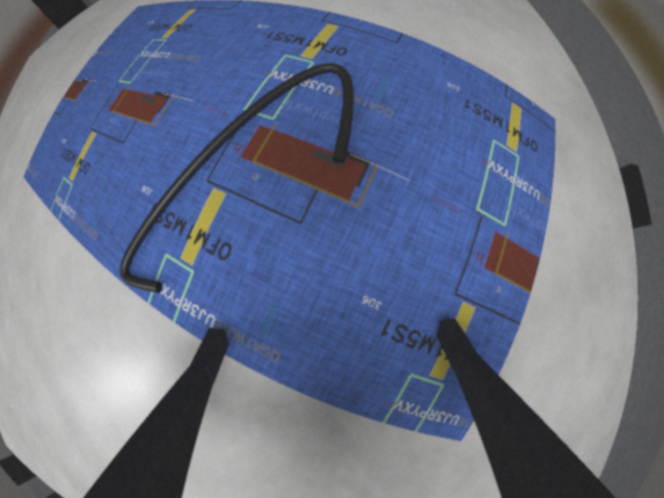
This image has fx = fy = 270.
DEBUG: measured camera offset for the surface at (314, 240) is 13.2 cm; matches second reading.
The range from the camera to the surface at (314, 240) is 13.2 cm.
